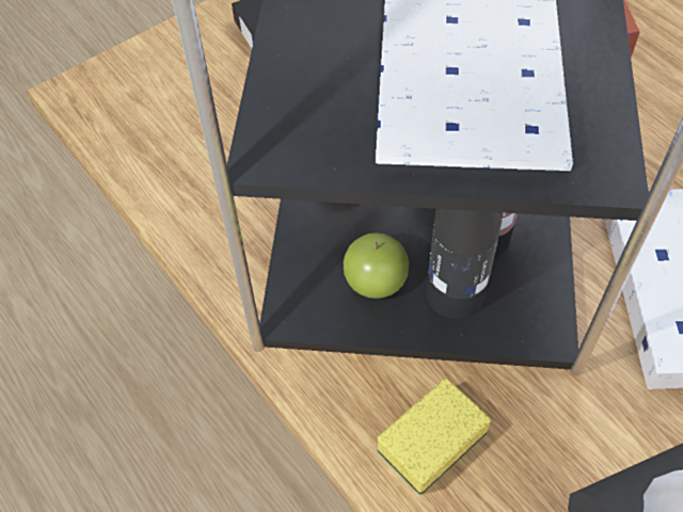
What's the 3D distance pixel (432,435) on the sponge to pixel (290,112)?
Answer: Looks like 0.319 m.
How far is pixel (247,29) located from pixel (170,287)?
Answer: It comes to 0.708 m.
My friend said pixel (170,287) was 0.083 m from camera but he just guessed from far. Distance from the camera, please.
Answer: Roughly 1.677 m from the viewpoint.
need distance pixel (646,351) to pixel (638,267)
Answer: It comes to 0.09 m.
